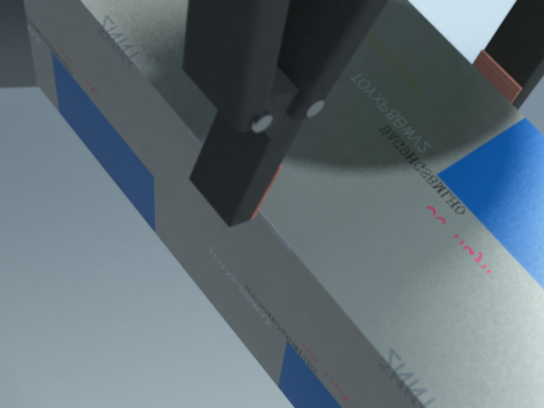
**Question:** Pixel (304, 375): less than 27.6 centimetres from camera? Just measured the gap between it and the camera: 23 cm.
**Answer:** yep

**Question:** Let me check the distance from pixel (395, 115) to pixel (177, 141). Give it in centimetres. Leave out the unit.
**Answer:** 3.9

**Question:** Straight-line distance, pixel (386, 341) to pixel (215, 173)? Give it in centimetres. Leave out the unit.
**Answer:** 3.9

